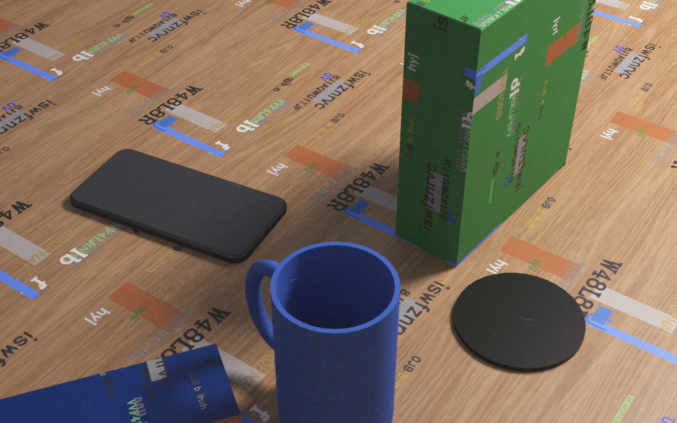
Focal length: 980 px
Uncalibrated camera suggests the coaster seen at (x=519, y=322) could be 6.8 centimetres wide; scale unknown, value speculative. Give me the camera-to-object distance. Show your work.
Actual span ≈ 8.8 cm
Edge pixels: (454, 307), (584, 336)
Span in pixels = √((584 - 454)² + (336 - 307)²) = 133 px
Depth = focal length × actual span / span in pixels = 980 × 8.8 / 133 = 64.8 cm
